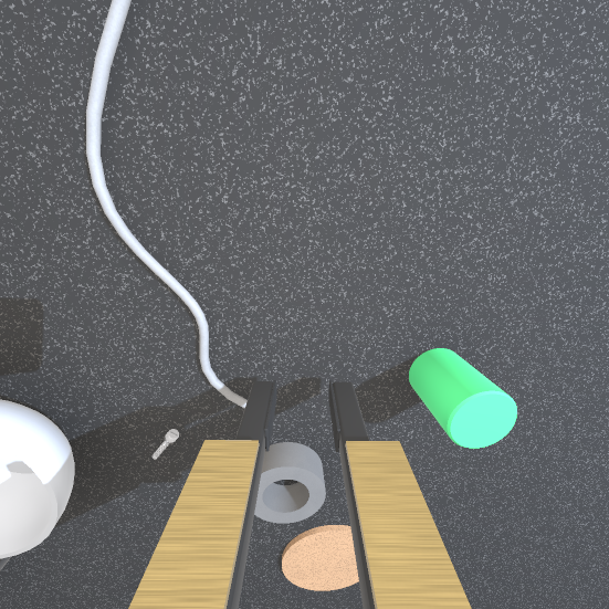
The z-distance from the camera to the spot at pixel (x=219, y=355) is 154mm.
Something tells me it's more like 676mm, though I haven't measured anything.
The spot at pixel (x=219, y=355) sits 154mm from the camera.
